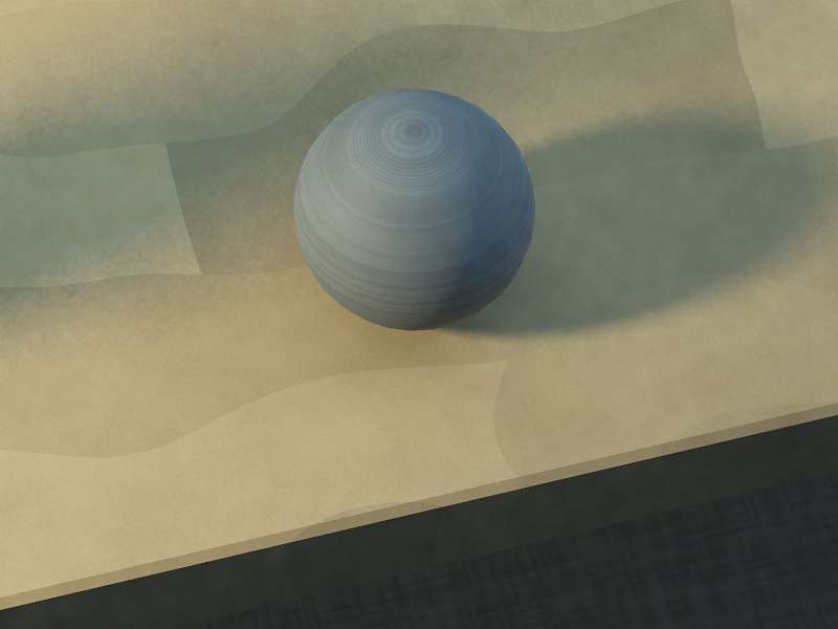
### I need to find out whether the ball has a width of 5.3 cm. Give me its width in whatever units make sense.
5.6 cm

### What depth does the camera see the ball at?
54.8 cm

